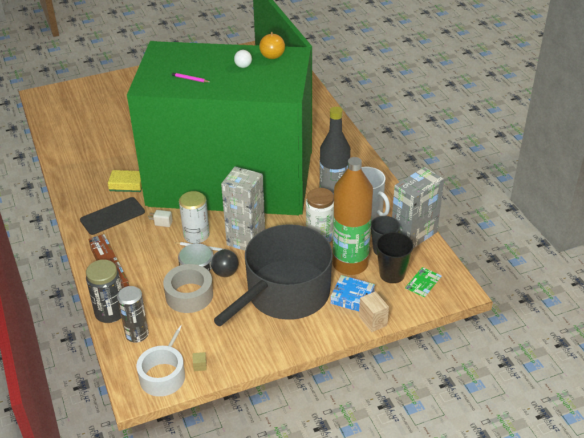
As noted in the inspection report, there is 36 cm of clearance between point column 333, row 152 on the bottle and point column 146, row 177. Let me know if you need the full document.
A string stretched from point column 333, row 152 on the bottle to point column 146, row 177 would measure 36 cm.
